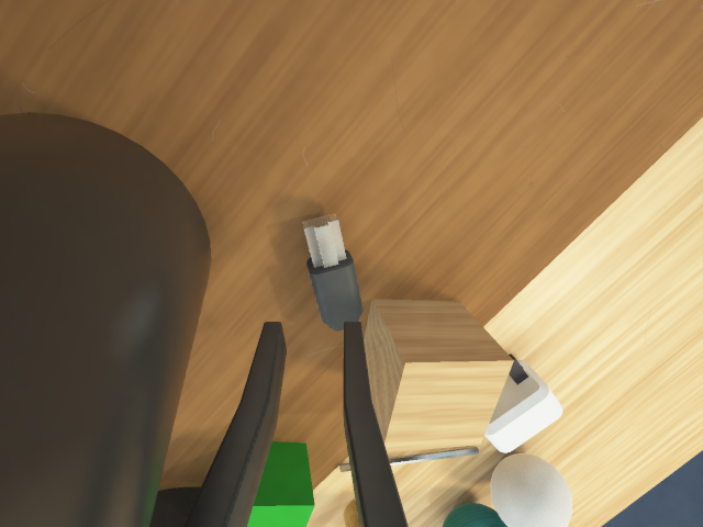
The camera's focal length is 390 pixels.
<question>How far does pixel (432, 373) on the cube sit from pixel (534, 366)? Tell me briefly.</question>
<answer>Looks like 9.7 cm.</answer>
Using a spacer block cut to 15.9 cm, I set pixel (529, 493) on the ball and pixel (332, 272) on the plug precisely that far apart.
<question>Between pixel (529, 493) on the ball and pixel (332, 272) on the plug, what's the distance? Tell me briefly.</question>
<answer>According to the information above, 15.9 cm.</answer>
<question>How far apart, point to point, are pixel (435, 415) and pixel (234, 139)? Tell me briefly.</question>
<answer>Straight line: 11.3 cm.</answer>
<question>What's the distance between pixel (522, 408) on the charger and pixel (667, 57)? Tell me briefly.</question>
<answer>14.7 cm</answer>
